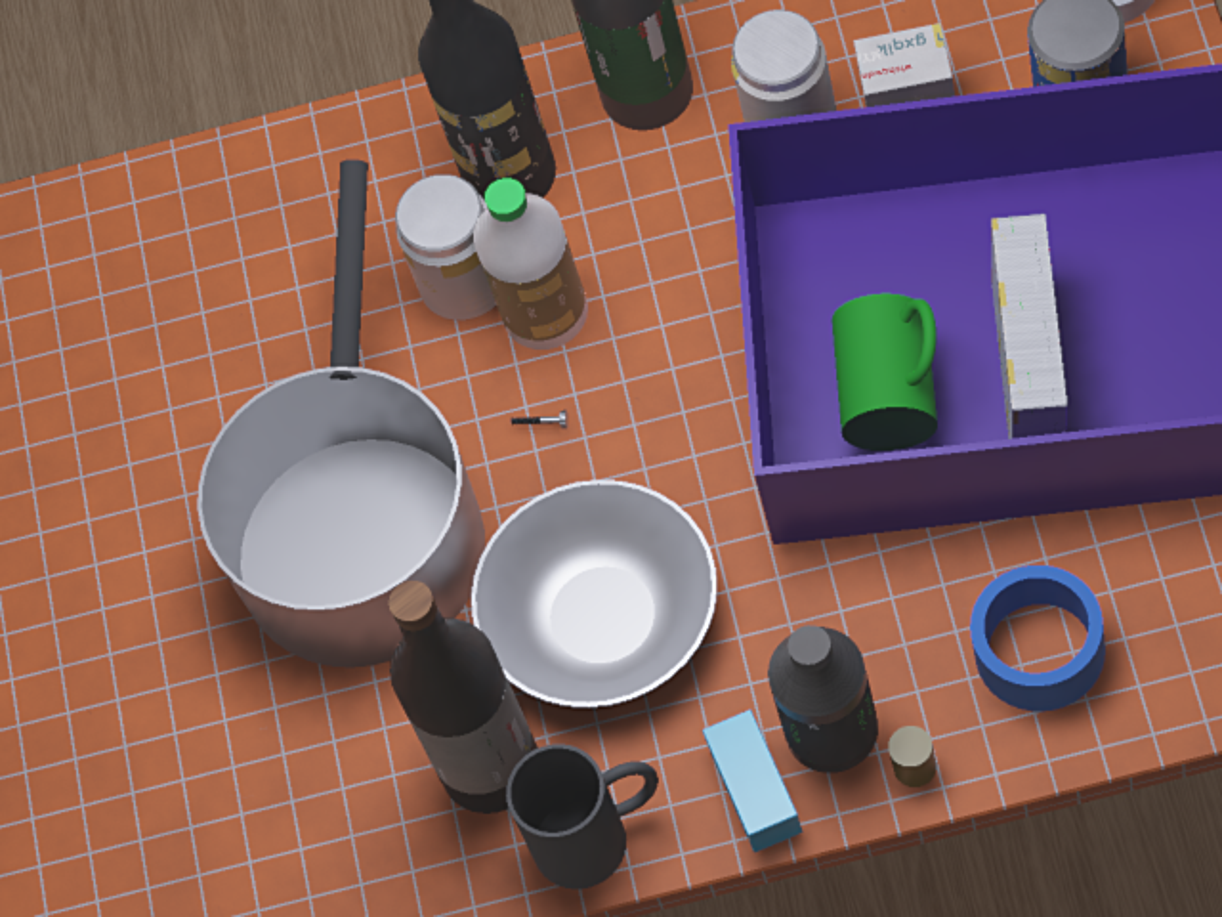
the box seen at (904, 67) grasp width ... 0.07 metres.
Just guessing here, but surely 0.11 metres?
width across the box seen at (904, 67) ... 0.07 metres.
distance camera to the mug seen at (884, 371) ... 2.89 metres.
